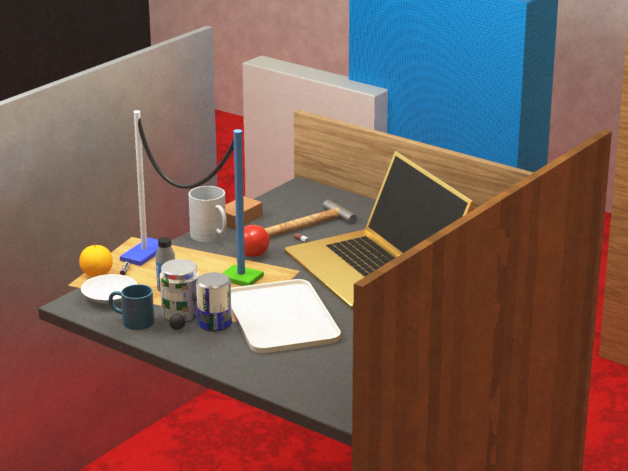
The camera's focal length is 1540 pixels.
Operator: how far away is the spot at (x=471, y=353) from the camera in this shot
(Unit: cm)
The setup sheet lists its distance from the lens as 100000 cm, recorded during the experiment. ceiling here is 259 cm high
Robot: I think there's been a mix-up: it looks like 320 cm, not 100000 cm.
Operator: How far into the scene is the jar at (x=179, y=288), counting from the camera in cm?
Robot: About 331 cm.
